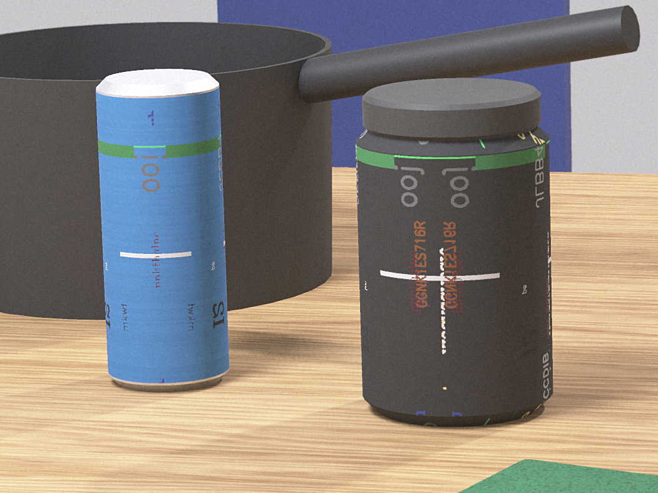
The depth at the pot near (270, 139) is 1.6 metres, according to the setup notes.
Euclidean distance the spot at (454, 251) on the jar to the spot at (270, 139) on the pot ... 0.26 metres
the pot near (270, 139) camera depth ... 1.6 metres
